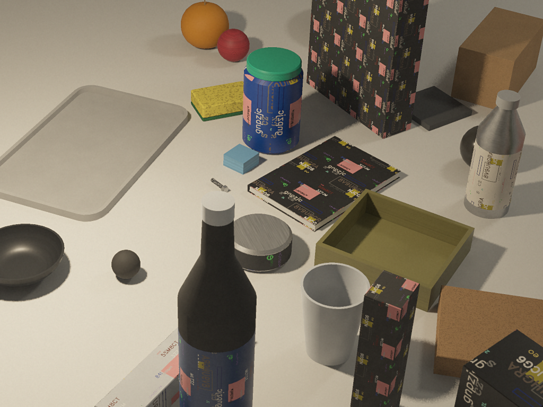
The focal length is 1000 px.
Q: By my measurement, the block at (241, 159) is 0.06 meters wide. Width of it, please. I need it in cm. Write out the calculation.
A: True size ≈ 6.0 cm (given)
So the width is 6.0 cm.
